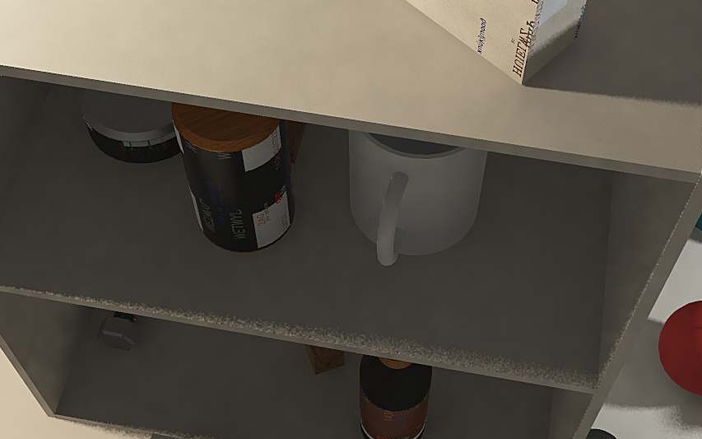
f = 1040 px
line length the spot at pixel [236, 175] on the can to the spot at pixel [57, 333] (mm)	325
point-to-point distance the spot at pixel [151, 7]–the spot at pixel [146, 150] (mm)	232
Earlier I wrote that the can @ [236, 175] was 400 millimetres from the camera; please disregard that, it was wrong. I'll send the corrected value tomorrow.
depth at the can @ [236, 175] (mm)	612
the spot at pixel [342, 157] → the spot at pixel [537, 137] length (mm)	297
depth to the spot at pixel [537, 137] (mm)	450
